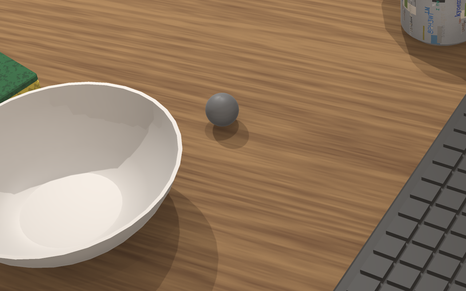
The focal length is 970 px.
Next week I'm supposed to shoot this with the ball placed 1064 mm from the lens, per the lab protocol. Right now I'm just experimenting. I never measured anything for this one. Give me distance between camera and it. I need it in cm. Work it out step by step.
Physical size ~ 2.6 cm
Endpoints: (210, 97), (233, 121)
Size in the image = sqrt((233 - 210)**2 + (121 - 97)**2) = 33 px
Depth = focal length * physical size / size in the image = 970 * 2.6 / 33 = 76.4 cm
